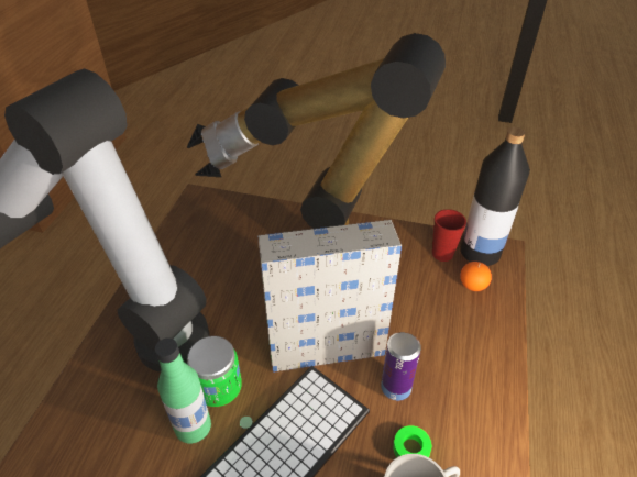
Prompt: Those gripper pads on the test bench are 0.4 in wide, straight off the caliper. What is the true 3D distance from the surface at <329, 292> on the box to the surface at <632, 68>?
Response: The straight-line distance between the surface at <329, 292> on the box and the surface at <632, 68> is 121.7 in.

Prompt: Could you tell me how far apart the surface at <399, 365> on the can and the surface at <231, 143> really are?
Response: The distance from the surface at <399, 365> on the can to the surface at <231, 143> is 20.4 in.

